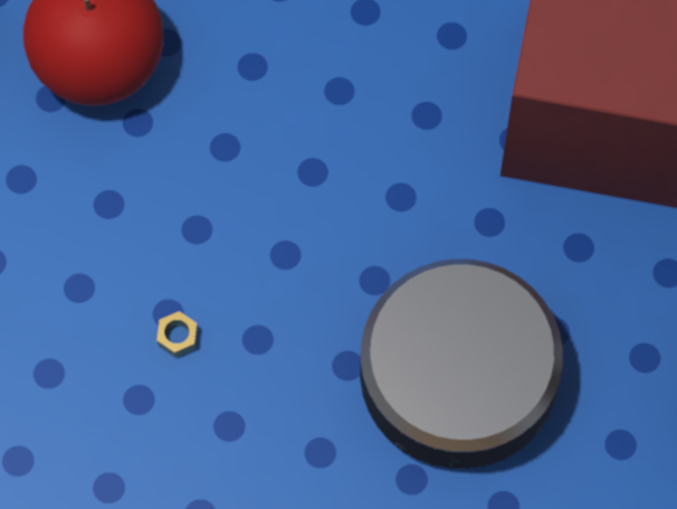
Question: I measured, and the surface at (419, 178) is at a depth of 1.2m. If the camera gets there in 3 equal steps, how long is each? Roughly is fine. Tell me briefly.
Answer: Going by the figure you gave, it's 0.4m.

